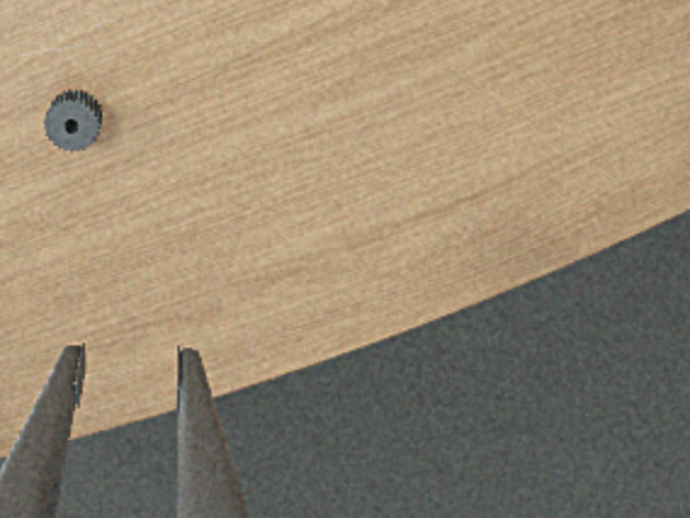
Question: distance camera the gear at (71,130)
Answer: ~417 mm

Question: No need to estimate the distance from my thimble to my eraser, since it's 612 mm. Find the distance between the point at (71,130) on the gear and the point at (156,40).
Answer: ~71 mm

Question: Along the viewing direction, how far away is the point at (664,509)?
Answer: ~1902 mm

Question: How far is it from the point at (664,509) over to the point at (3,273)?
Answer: ~1914 mm

